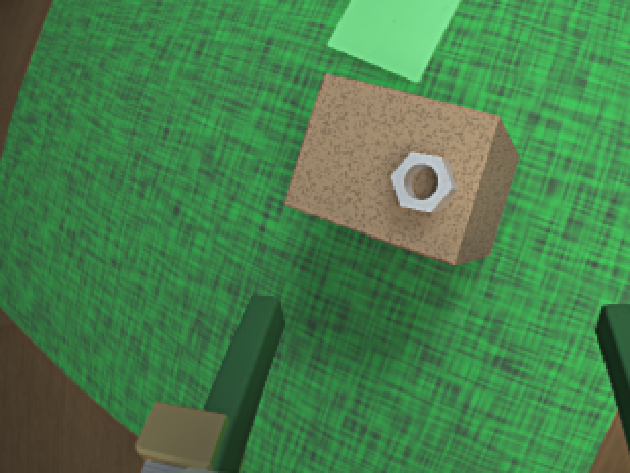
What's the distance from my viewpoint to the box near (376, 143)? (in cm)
19.1 cm
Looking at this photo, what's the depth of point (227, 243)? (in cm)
34 cm
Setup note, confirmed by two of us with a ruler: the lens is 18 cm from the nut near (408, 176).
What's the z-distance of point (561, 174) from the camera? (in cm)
24.7 cm
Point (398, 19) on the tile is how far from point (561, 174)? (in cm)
13.4 cm
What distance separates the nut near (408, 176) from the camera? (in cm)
18 cm
